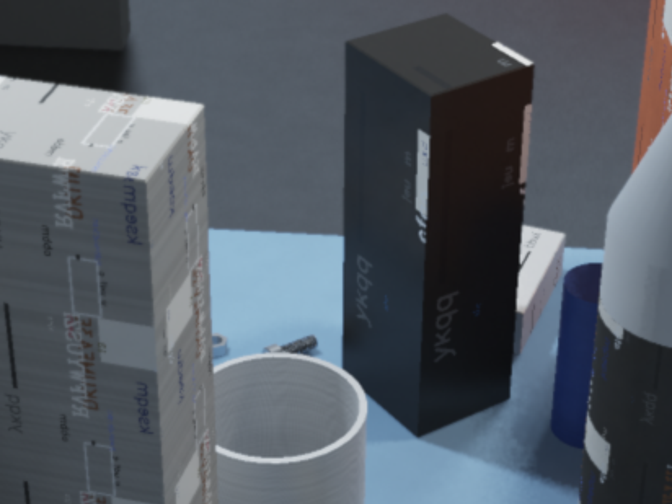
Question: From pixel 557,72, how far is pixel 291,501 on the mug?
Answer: Approx. 260.1 centimetres.

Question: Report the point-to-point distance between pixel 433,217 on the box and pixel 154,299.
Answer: Approx. 27.1 centimetres.

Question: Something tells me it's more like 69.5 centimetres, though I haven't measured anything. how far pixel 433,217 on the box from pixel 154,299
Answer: Approx. 27.1 centimetres.

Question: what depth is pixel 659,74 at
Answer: Approx. 89.9 centimetres.

